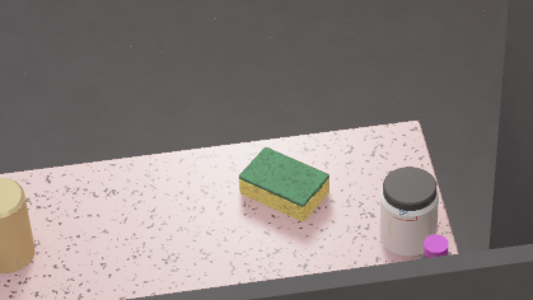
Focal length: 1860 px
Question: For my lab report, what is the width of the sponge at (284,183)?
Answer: 0.07 m.

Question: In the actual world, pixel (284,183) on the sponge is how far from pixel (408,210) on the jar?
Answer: 0.2 m.

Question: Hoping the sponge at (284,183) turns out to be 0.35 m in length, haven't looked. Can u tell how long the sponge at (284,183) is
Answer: 0.11 m.

